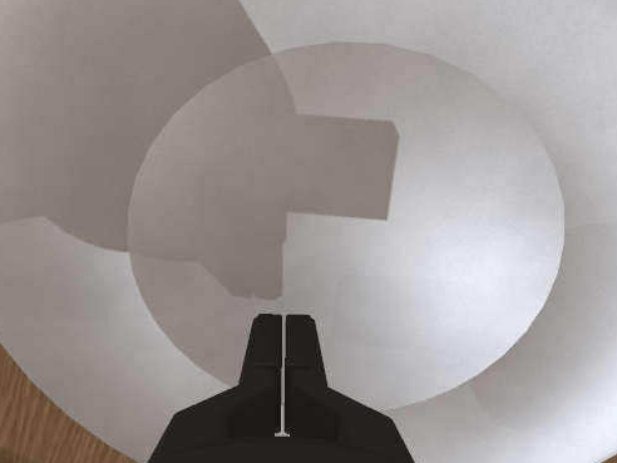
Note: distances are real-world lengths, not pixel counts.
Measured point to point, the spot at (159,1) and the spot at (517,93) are 8.7 cm apart.
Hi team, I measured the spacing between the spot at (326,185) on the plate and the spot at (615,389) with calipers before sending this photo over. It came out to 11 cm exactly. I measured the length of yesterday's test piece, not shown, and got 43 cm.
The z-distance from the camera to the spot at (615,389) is 14.1 cm.
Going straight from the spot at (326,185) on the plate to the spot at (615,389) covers 11 cm.
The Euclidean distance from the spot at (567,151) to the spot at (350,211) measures 5.5 cm.
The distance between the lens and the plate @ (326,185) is 12.1 cm.
